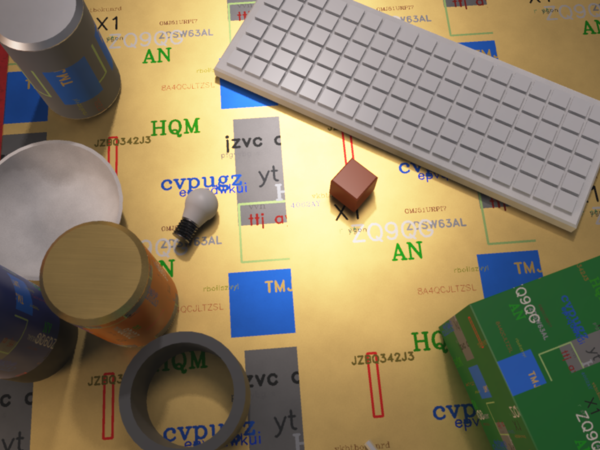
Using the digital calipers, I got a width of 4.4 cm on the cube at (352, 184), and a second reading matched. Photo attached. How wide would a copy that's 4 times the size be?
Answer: That comes to 17.6 cm.
